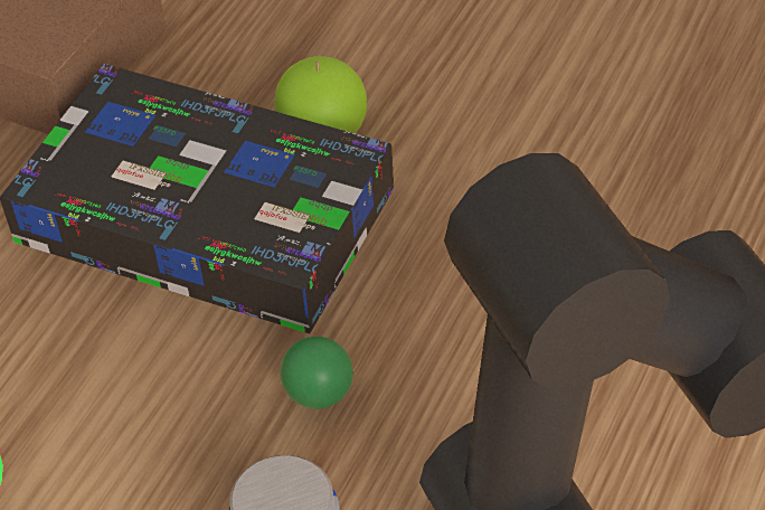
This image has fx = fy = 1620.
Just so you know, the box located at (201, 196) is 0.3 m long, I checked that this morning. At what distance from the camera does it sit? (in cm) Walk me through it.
Actual size: about 30.0 cm, as given
Edge pixels: (41, 143), (362, 242)
Size in the image = sqrt((362 - 41)^2 + (242 - 143)^2) = 336 px
Depth = focal length * actual size / size in the image = 1620 * 30.0 / 336 = 144.6 cm
